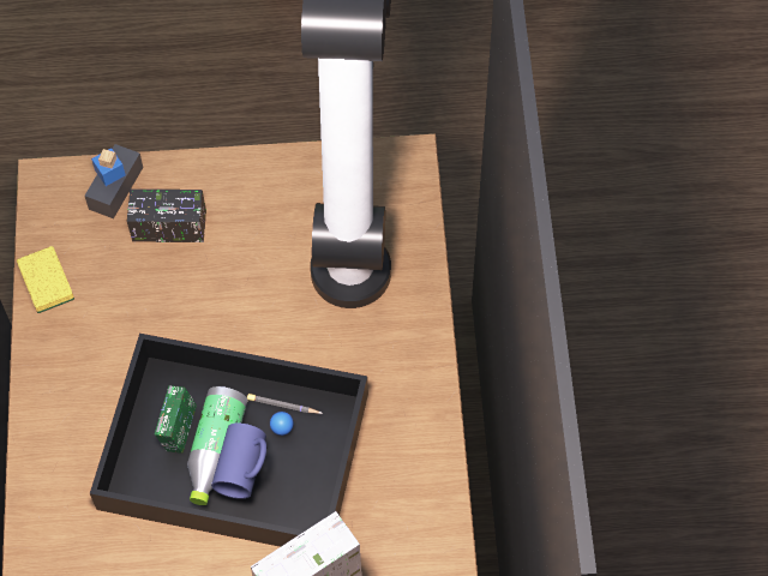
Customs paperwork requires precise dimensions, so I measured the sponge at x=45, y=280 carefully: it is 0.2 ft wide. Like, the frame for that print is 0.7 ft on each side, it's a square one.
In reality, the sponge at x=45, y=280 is 0.2 ft wide.
